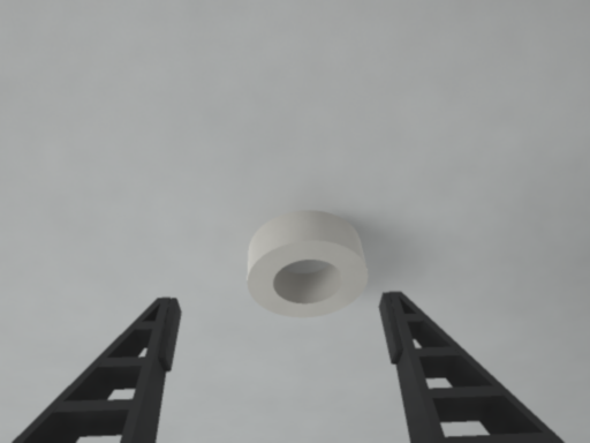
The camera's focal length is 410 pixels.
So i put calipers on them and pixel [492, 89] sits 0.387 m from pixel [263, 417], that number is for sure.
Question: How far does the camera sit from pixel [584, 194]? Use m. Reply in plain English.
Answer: Depth: 0.243 m.

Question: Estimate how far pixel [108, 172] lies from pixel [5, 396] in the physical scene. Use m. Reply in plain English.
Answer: 0.298 m

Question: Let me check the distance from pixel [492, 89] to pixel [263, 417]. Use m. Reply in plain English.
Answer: Straight line: 0.387 m.

